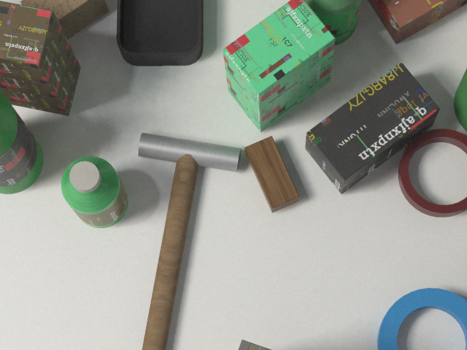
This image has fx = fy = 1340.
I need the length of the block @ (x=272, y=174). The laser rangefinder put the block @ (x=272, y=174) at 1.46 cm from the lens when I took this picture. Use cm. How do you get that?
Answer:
1.46 cm can't be right, so I'll go by the picture.
Depth: about 146.1 cm
Endpoints: (257, 141), (286, 206)
Apparent size = sqrt((286 - 257)^2 + (206 - 141)^2) = 71 px
Actual size = depth * apparent size / focal length = 146.1 * 71 / 1340 = 7.7 cm
